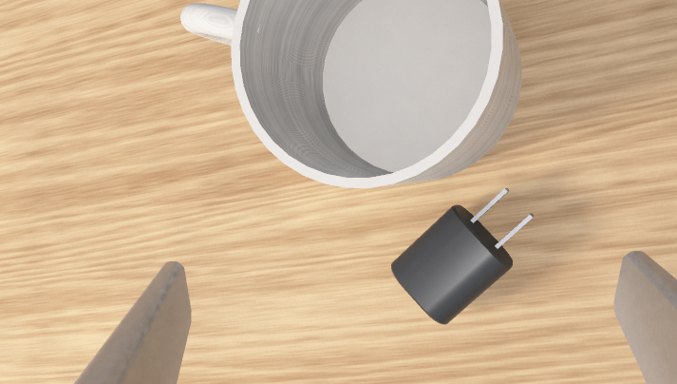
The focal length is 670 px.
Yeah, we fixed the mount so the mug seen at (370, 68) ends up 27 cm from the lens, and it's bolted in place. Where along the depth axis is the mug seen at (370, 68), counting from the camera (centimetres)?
27 cm.
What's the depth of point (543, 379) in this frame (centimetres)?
26 cm.
